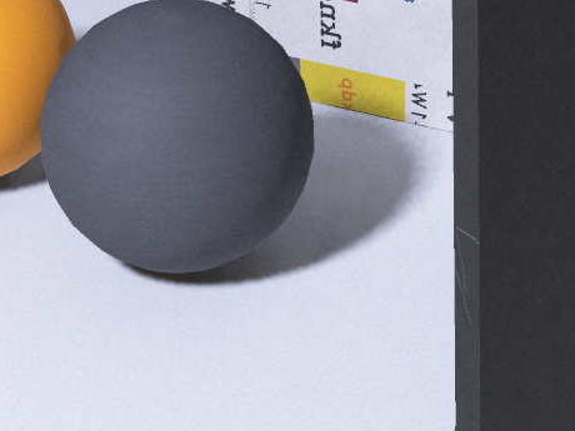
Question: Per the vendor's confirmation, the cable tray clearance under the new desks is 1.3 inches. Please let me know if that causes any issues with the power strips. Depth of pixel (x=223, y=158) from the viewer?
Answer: 56.9 inches

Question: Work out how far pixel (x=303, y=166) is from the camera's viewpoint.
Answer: 57.7 inches

